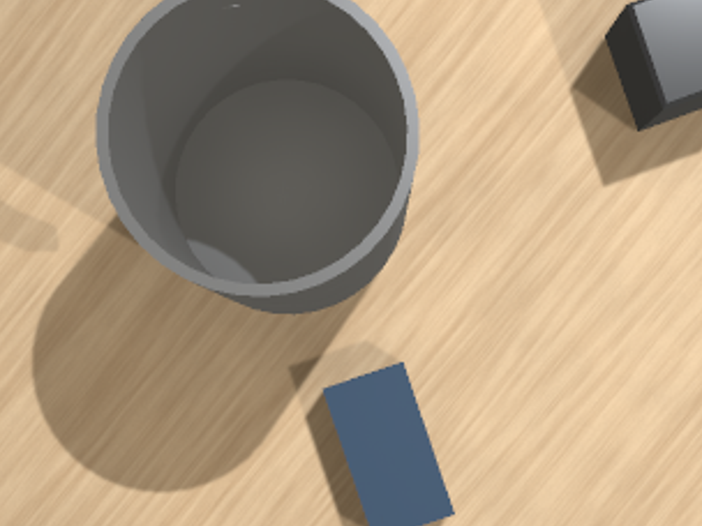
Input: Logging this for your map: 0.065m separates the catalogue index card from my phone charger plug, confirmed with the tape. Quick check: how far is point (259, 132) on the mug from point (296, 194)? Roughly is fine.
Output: 0.02m.
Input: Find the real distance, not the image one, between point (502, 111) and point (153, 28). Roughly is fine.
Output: 0.13m.
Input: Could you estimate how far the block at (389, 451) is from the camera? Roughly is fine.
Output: 0.34m.
